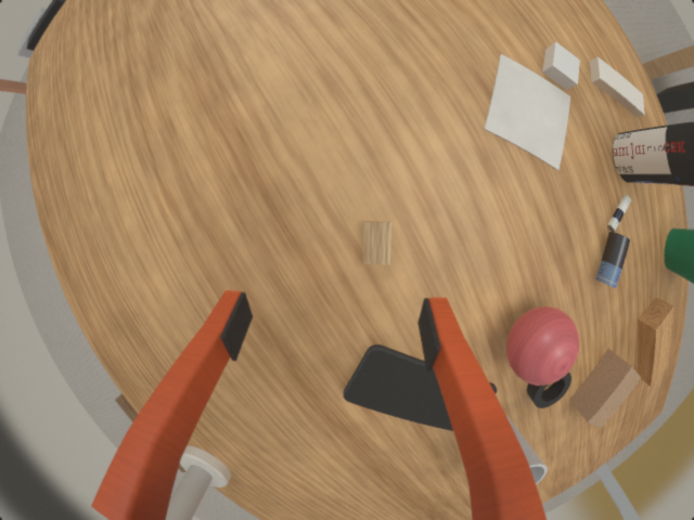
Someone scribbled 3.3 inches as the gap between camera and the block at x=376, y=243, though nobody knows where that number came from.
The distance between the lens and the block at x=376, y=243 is 7.5 inches.
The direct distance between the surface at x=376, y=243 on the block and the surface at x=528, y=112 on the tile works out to 6.8 inches.
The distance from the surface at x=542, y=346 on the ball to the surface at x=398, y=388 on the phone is 5.1 inches.
